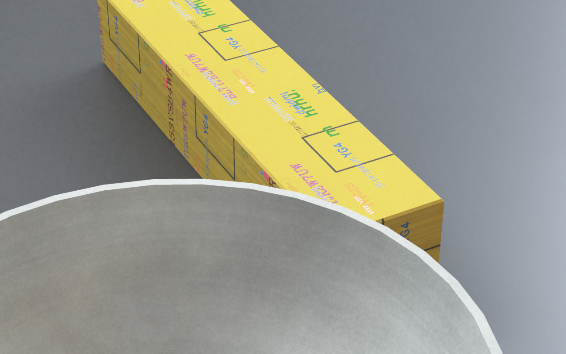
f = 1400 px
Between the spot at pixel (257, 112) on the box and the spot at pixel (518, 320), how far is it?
4.7 in.

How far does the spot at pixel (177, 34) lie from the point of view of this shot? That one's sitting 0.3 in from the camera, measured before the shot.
Roughly 21.9 in. The 0.3 in figure must have the wrong number or unit.

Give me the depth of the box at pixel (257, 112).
20.1 in.

